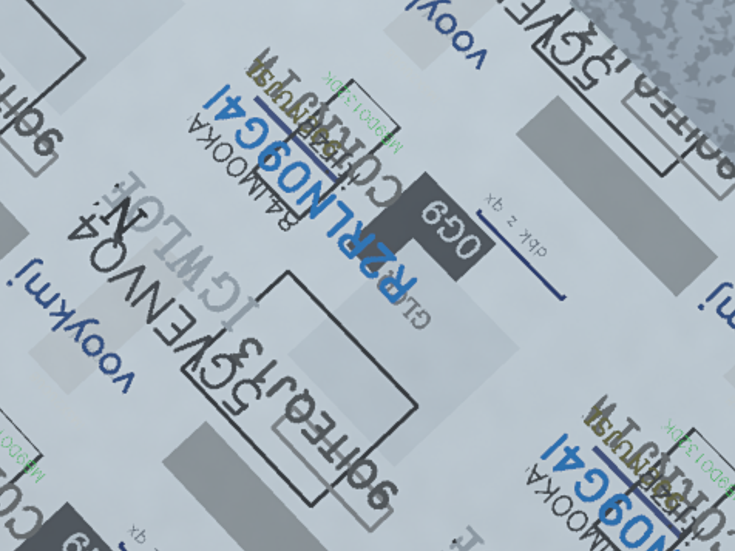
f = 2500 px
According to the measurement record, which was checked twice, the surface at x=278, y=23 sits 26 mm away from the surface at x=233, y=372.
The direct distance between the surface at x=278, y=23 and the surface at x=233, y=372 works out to 26 mm.
